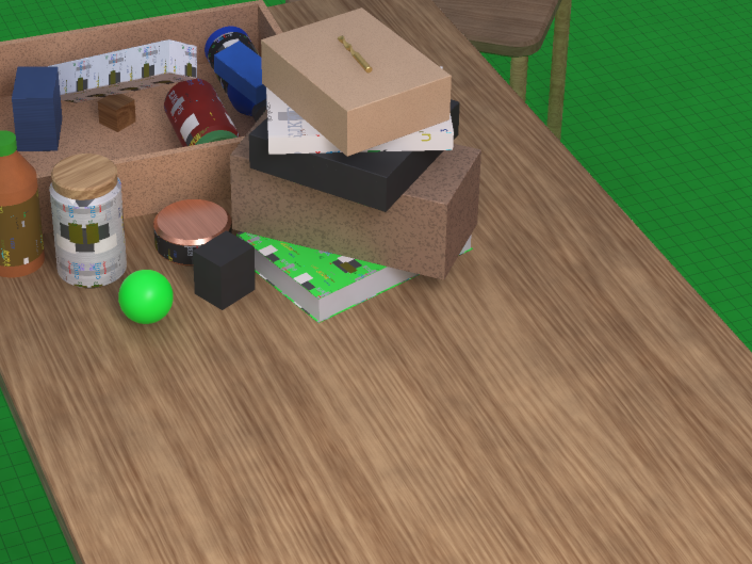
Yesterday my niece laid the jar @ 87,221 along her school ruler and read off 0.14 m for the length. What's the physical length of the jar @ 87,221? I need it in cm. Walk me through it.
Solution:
Real span ≈ 14.0 cm (your figure)
So the length is 14.0 cm.
